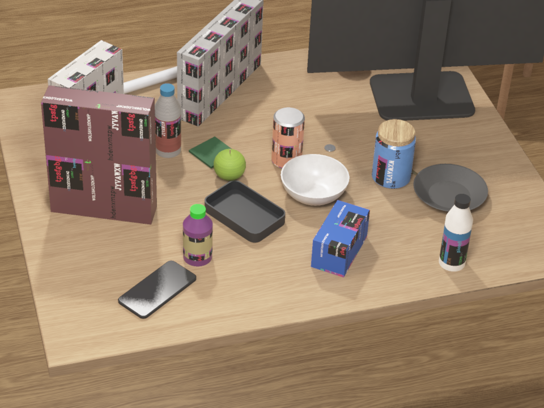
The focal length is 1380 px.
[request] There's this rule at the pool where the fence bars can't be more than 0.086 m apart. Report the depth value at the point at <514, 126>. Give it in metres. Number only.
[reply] 4.57
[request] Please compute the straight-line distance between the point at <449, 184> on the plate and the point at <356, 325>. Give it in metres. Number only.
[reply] 1.01
